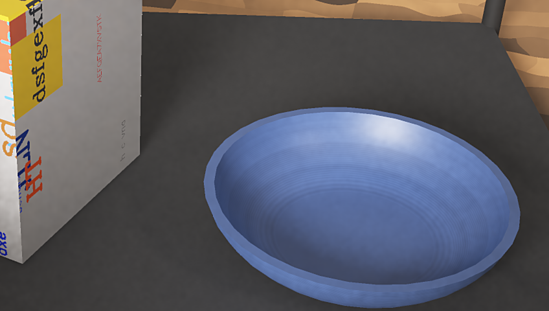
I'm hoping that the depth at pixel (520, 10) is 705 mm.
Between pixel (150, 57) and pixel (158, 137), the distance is 56 mm.
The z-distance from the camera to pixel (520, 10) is 512 mm.
